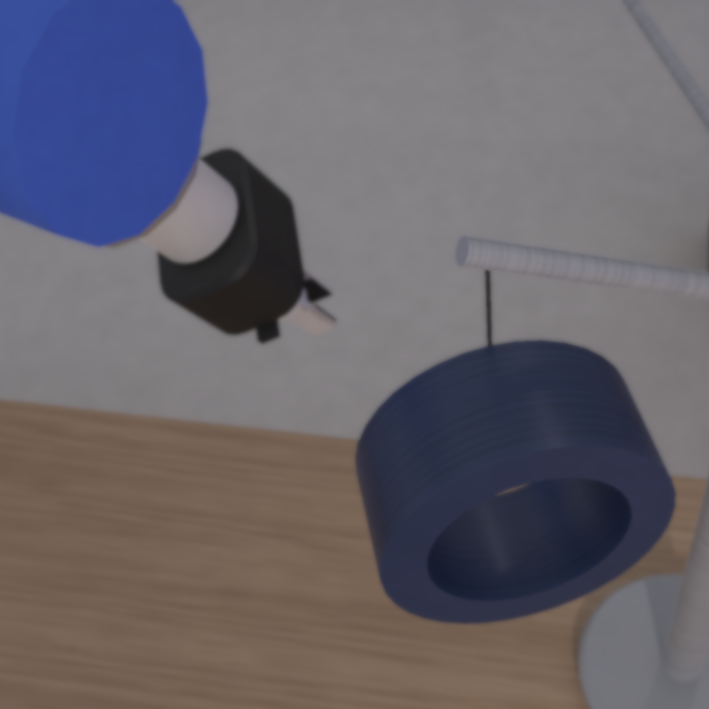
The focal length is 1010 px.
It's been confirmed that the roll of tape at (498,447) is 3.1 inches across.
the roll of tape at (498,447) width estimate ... 3.1 inches
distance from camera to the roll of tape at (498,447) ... 9.7 inches
